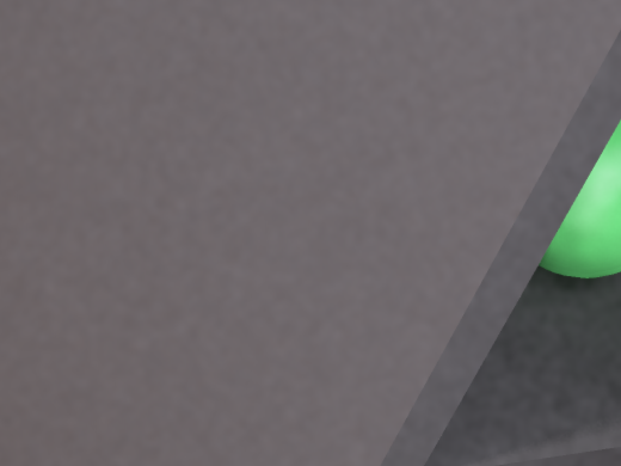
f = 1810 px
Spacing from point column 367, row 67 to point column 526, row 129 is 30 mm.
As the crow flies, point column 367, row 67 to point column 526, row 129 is 30 mm.
